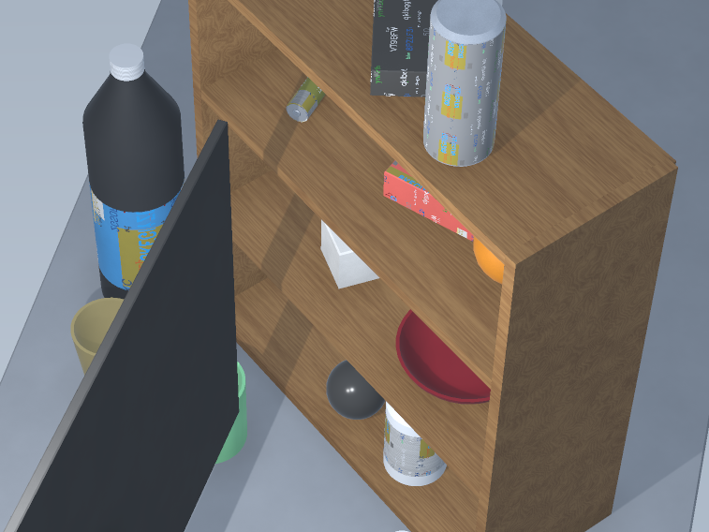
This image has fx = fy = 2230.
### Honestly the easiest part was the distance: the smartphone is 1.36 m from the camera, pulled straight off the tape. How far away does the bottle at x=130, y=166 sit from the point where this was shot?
The depth is 1.97 m.

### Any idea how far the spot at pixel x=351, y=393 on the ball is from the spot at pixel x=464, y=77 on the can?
About 0.51 m.

